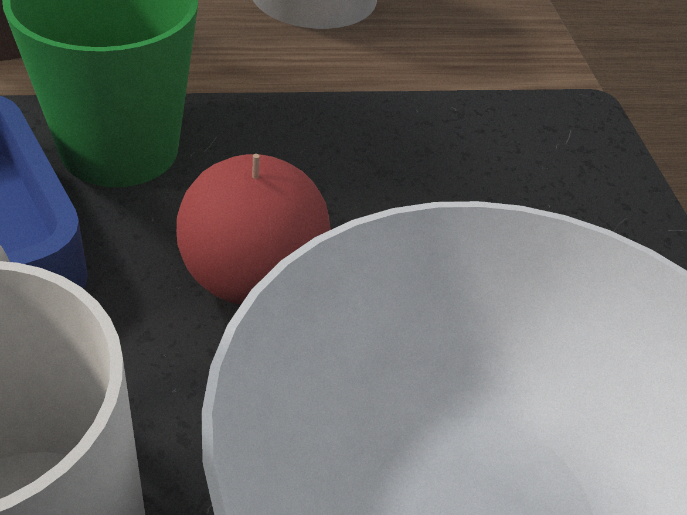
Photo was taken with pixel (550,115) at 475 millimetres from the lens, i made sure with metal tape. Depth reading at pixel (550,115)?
475 millimetres.
